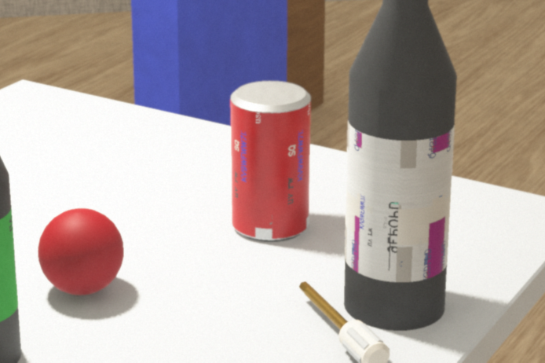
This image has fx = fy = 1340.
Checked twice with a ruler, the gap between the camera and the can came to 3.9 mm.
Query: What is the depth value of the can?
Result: It looks closer to 1088 mm, so I'd double-check that 3.9 mm.
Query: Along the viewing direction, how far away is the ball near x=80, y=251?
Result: 1000 mm
